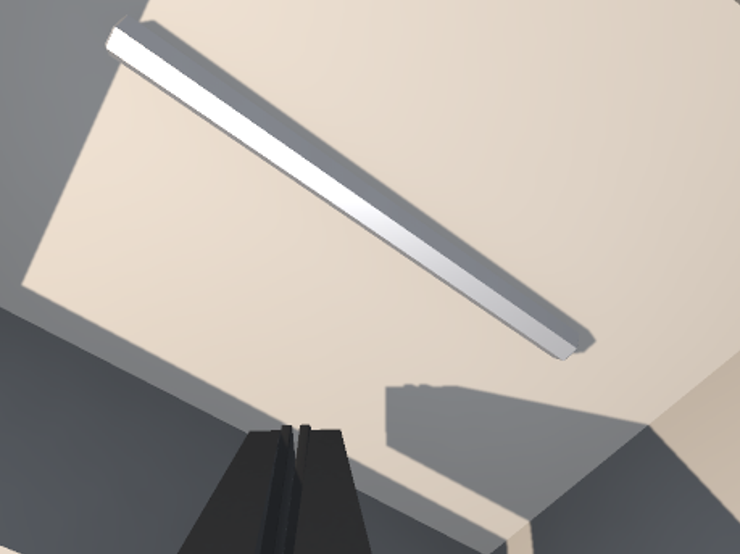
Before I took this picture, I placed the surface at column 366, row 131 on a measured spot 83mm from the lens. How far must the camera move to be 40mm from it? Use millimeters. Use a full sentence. That comes to 43mm.
